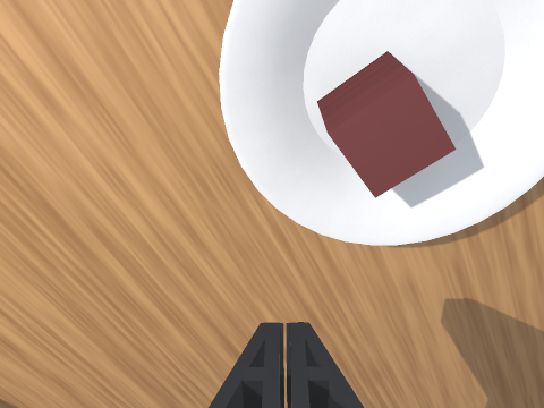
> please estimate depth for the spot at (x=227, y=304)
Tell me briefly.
That's 23.7 cm.
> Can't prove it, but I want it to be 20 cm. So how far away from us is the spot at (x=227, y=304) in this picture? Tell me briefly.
Estimated at 23.7 cm.
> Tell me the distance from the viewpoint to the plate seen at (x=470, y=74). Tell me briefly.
Estimated at 16.5 cm.
